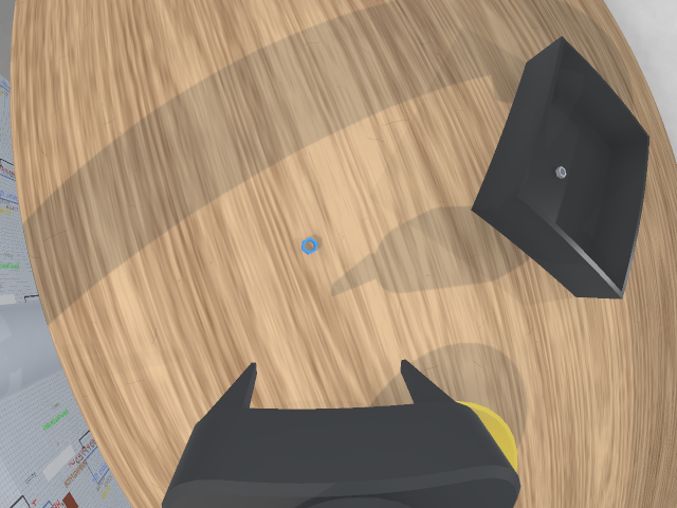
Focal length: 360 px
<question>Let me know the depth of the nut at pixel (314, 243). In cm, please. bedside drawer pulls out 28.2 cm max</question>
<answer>23.7 cm</answer>
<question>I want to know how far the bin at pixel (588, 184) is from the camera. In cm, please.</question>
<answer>30.5 cm</answer>
